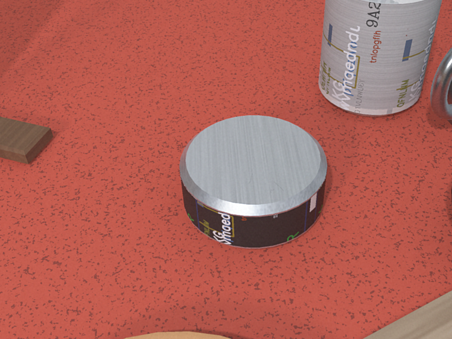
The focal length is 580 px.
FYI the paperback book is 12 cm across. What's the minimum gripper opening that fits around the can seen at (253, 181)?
8 cm
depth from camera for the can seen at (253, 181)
31.7 cm
